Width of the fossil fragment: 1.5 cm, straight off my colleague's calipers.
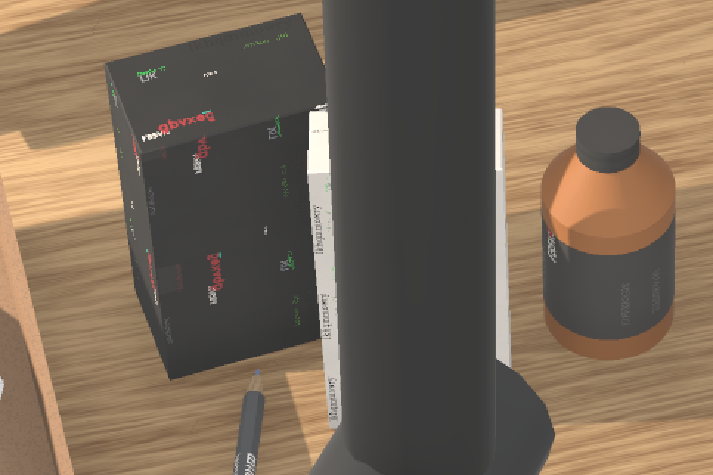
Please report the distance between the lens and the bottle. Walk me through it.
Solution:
Physical size ≈ 6.2 cm
Edges: (542, 233), (673, 233)
Size in the image = 673 − 542 = 131 px
Focal length ≈ 4200 px
Depth = focal length × physical size ÷ size in the image = 4200 × 6.2 ÷ 131 = 198.8 cm
